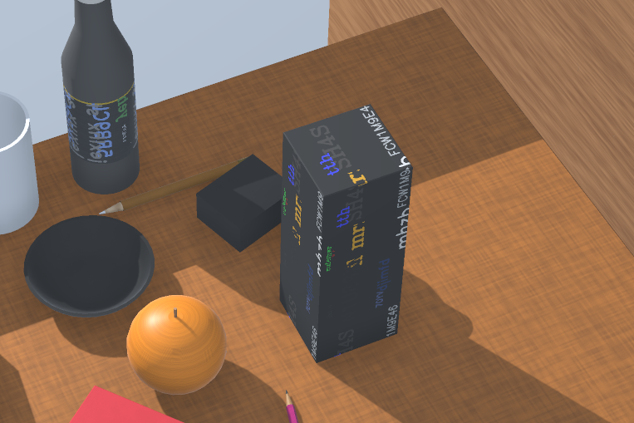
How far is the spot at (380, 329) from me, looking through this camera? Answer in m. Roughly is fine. Around 1.6 m
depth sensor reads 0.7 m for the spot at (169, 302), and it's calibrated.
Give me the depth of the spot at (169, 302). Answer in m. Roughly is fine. 0.7 m
